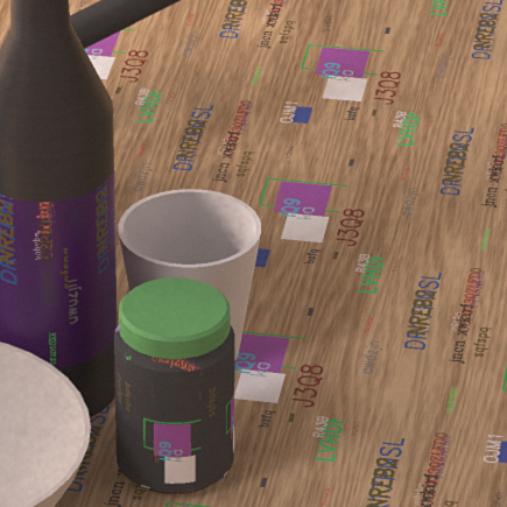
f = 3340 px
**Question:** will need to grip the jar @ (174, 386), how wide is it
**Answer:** The jar @ (174, 386) has a width of 6 centimetres.

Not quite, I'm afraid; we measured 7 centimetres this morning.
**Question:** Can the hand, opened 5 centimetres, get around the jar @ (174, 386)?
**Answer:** No.

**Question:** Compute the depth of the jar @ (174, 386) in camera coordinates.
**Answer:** The z-distance from the camera to the jar @ (174, 386) is 197 centimetres.

